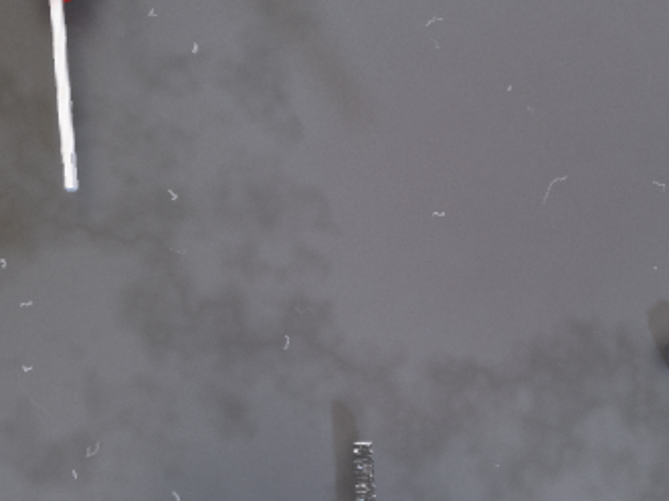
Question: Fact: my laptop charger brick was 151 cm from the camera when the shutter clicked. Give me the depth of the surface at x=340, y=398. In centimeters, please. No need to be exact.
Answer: 18 cm

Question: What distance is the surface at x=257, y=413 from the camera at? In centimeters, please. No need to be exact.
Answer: 18 cm

